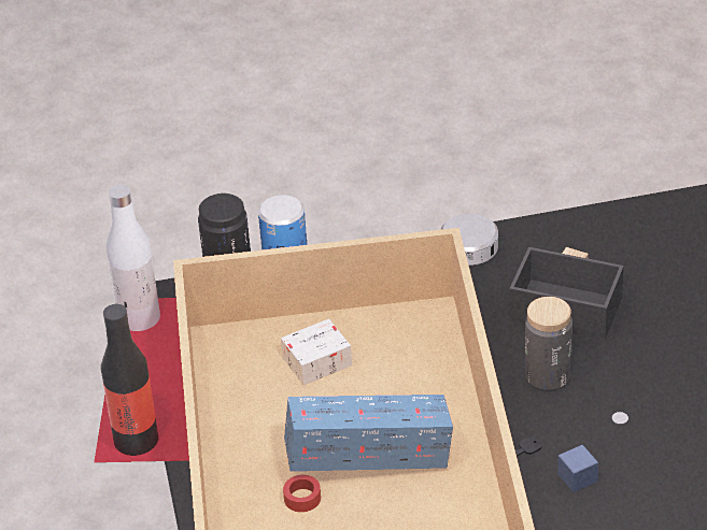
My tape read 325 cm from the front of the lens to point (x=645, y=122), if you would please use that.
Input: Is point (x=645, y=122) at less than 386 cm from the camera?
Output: Yes.
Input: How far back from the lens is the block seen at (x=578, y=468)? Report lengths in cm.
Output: Approximately 200 cm.
